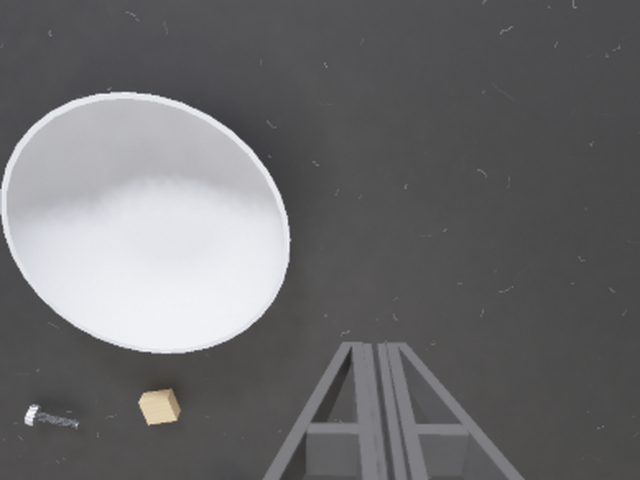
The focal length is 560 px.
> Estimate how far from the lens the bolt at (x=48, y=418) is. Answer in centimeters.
It's 42.2 cm away.
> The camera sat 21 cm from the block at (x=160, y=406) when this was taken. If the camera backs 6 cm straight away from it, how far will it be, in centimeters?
That comes to 27 cm.
